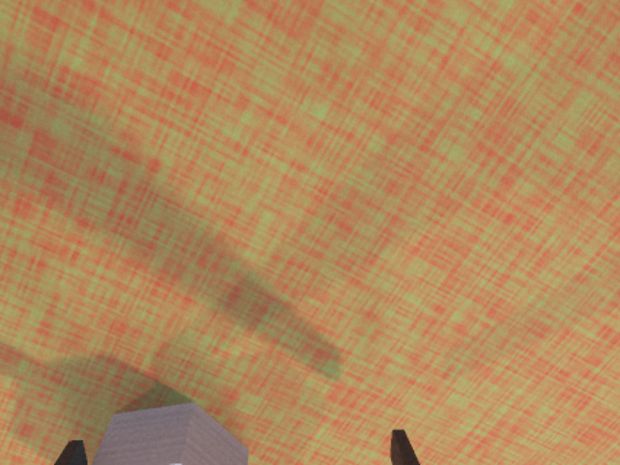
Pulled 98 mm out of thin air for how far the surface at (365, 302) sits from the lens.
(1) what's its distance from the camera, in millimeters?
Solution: 120
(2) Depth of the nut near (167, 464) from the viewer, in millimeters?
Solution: 110
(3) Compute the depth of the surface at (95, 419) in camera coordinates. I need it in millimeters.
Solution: 129
